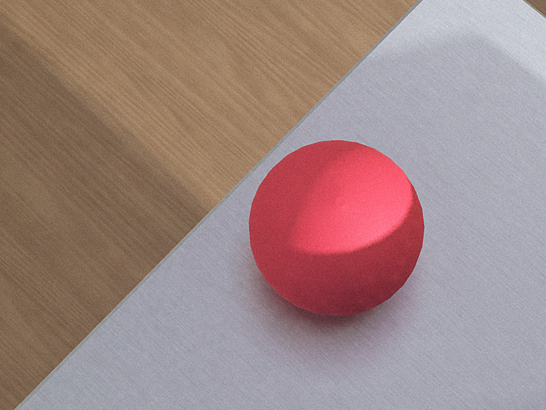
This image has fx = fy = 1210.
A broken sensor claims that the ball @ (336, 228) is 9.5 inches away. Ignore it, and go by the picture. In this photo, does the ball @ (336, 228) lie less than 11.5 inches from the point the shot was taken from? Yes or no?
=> no
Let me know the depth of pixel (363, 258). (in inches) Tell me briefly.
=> About 17.7 inches.
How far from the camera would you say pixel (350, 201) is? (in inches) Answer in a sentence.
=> That's 17.7 inches.
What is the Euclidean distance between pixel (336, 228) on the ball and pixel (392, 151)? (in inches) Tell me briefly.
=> ~3.6 inches
